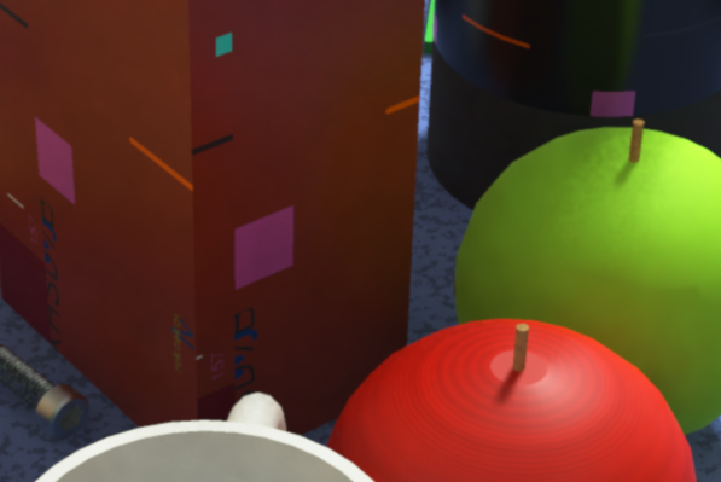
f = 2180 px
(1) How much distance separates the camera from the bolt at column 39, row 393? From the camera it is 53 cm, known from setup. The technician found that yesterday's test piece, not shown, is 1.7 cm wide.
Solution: 53 cm
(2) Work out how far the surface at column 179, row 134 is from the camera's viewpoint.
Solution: 47 cm
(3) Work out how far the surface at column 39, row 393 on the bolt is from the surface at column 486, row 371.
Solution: 14 cm
